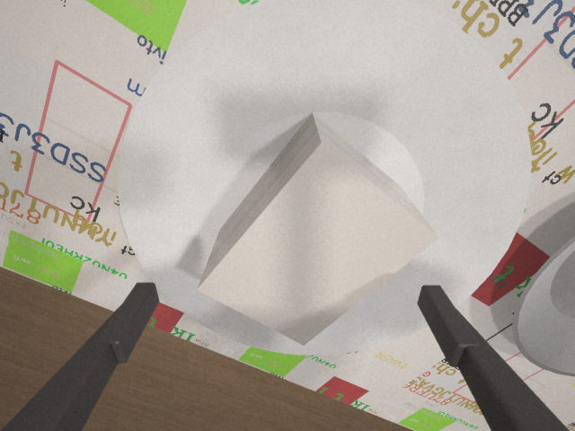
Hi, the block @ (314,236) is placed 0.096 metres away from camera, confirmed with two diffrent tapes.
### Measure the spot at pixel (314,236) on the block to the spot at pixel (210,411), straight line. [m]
1.704 metres

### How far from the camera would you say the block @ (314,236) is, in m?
0.096 metres

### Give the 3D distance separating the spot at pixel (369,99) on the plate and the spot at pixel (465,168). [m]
0.049 metres

